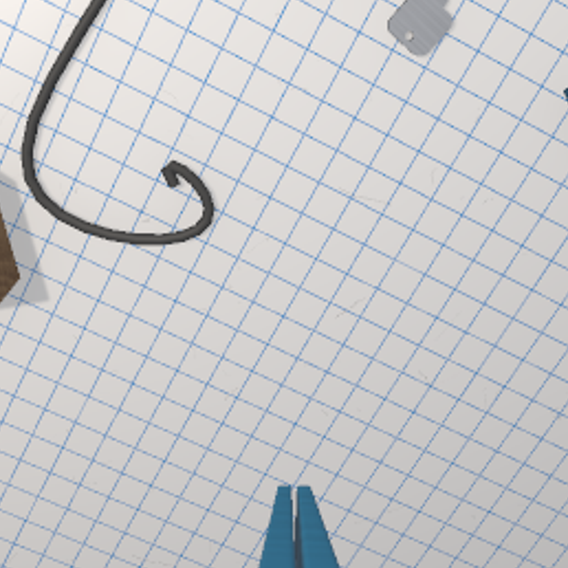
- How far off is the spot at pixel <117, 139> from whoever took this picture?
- 33.6 cm
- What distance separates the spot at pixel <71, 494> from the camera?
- 40.5 cm
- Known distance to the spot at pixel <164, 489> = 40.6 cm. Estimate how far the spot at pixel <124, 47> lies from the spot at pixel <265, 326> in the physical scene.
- 14.8 cm
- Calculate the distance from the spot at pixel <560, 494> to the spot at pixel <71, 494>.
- 25.9 cm
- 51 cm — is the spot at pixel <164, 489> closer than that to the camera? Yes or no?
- yes
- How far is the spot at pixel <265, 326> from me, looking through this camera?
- 37.4 cm
